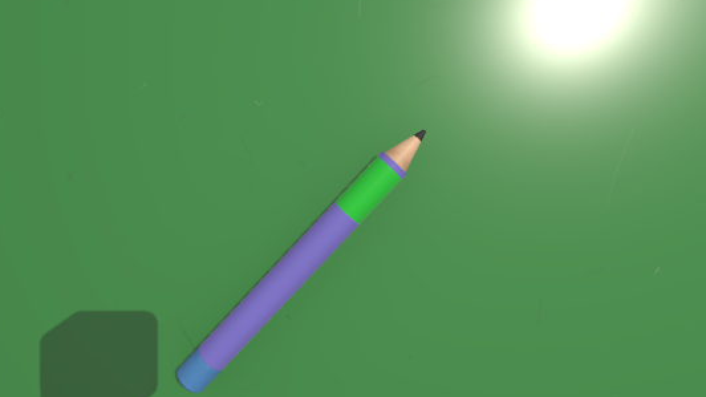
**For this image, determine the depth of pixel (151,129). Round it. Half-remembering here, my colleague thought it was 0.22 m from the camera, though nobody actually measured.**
0.18 m

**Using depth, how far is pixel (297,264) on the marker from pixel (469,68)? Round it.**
0.09 m

